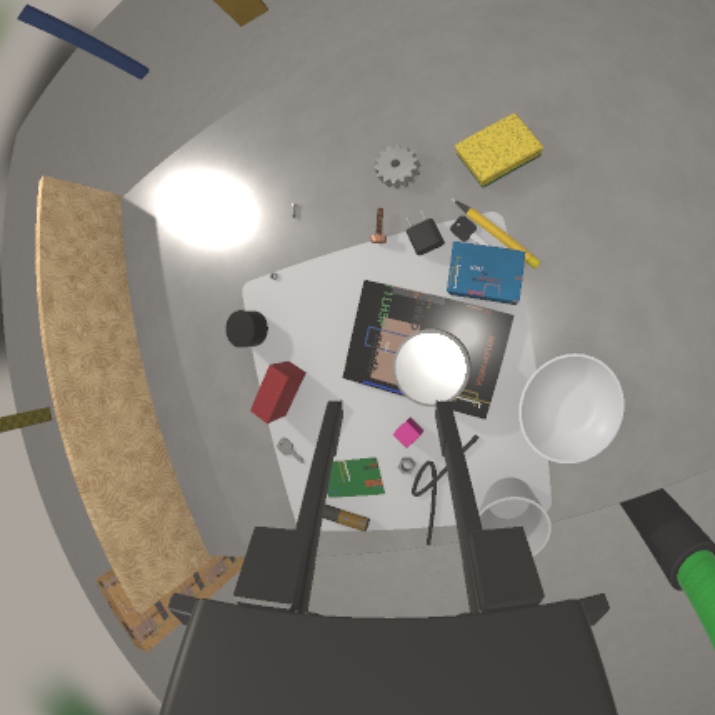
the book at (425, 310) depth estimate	41.8 cm
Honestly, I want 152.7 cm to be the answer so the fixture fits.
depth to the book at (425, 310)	41.8 cm
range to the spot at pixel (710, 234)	29 cm
